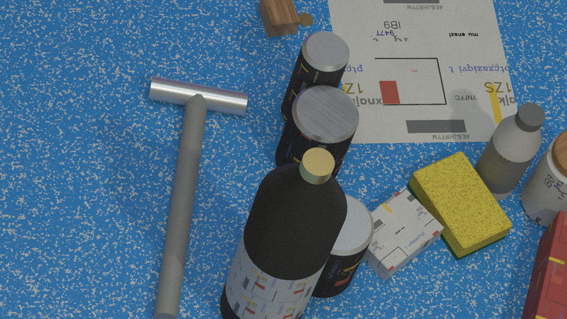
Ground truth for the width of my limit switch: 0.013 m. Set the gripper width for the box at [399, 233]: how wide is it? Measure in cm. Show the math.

Distance ≈ 182.1 cm
Edges: (362, 258), (425, 208)
Span in pixels = √((425 − 362)² + (258 − 208)²) = 80 px
Focal length ≈ 1650 px
Real span = distance × span in pixels / focal length = 182.1 × 80 / 1650 = 8.8 cm
